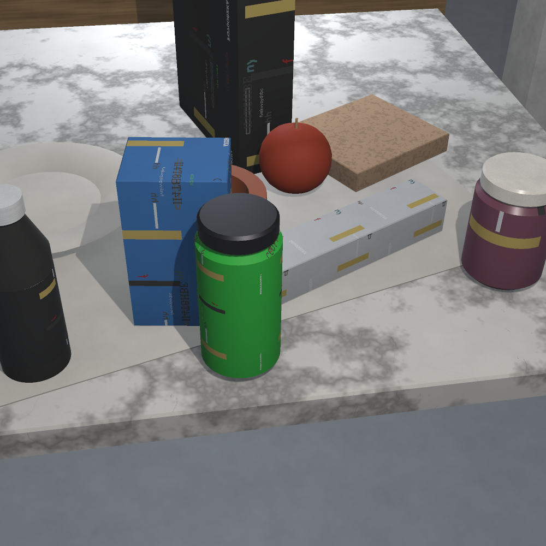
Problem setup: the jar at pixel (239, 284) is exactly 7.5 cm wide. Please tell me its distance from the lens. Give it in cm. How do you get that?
Physical size = 7.5 cm (given)
Opposite edges: (197, 285), (281, 285)
Size in pixels = 281 - 197 = 84 px
Focal length ≈ 810 px
Distance = focal length · physical size / size in pixels = 810 · 7.5 / 84 = 72.3 cm
